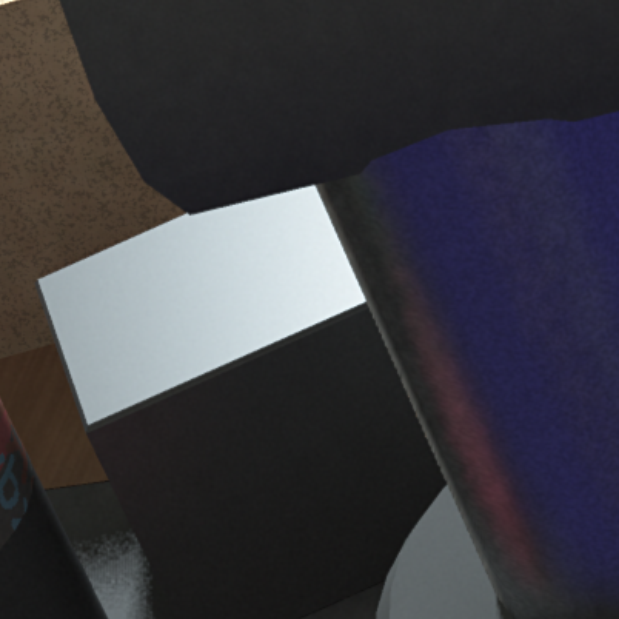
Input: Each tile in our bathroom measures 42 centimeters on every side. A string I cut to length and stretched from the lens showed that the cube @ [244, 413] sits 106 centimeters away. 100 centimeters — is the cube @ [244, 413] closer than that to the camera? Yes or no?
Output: No.
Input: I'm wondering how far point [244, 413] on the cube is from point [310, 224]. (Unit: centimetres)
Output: 5 centimeters.
